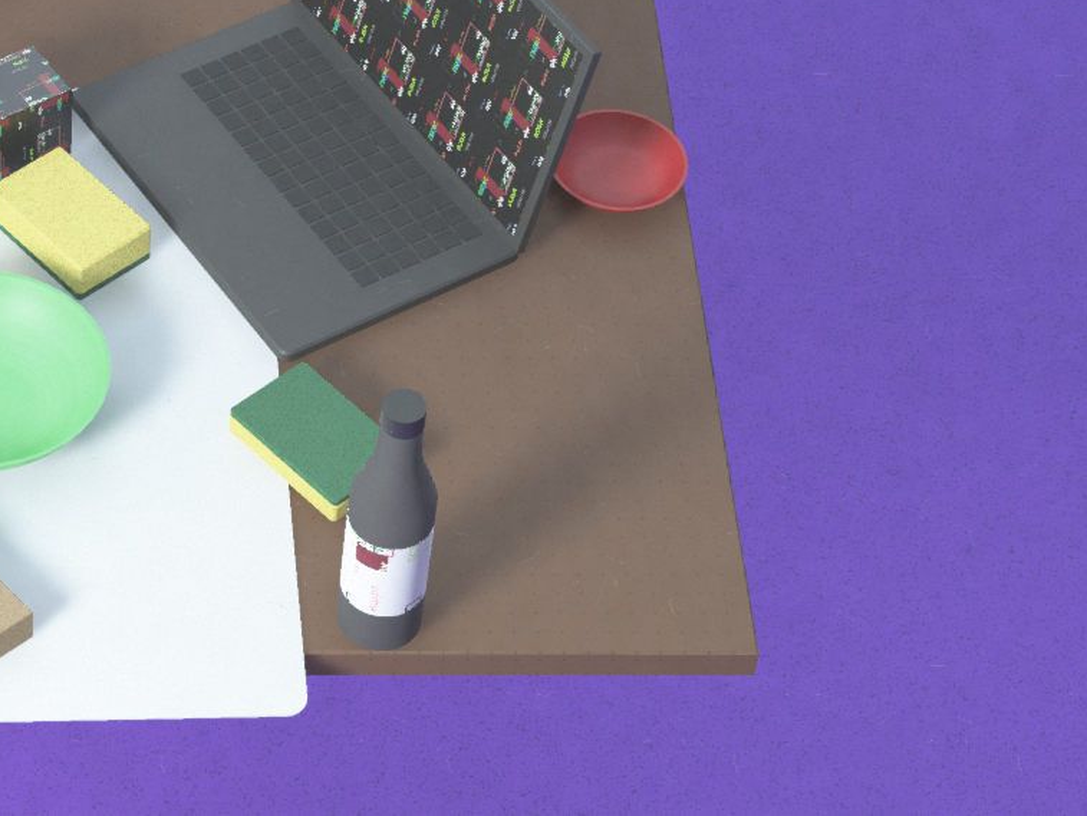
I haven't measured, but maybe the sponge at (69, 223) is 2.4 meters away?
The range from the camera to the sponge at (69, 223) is 2.8 meters.
